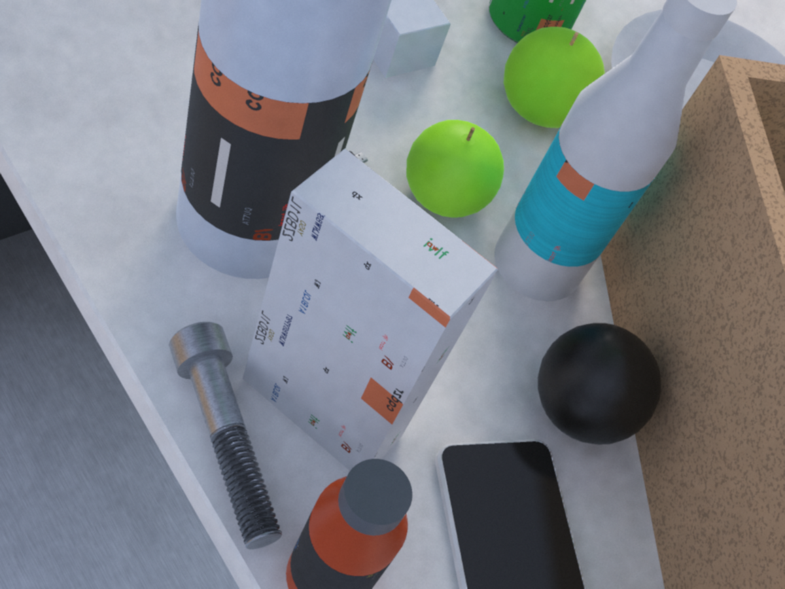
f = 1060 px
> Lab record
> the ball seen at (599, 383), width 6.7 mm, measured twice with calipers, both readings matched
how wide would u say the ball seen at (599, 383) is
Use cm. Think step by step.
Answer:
6.7 mm can't be right, so I'll go by the picture.
Distance ~ 59.2 cm
Edge pixels: (538, 383), (660, 383)
Apparent span = 660 - 538 = 122 px
True span = distance * apparent span / focal length = 59.2 * 122 / 1060 = 6.8 cm
